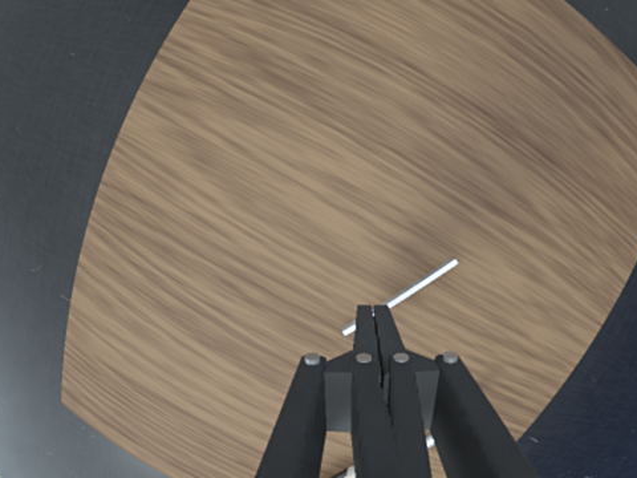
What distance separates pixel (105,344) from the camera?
187mm
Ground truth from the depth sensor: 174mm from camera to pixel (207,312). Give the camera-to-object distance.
174mm
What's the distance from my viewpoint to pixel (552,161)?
143mm
